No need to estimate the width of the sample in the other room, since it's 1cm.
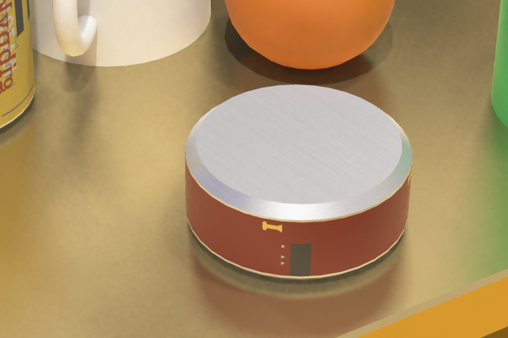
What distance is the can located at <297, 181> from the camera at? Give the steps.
Actual span ~ 8.3 cm
Edge pixels: (185, 182), (410, 182)
Span in pixels = 410 - 185 = 225 px
Focal length ~ 1810 px
Distance = focal length * actual span / span in pixels = 1810 * 8.3 / 225 = 66.8 cm
